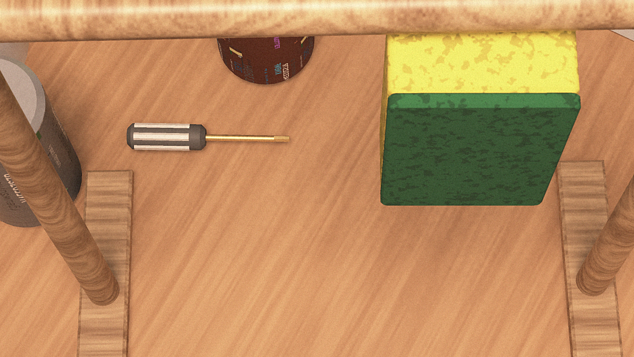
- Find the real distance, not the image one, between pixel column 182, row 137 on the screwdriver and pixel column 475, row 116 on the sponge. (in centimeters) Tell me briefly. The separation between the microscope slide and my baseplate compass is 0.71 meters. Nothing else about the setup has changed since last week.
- Straight line: 38.9 centimetres.
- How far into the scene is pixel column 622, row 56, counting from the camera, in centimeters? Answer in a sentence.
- Its depth is about 89 centimetres.
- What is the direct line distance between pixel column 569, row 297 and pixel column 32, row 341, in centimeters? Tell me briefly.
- About 33.1 centimetres apart.
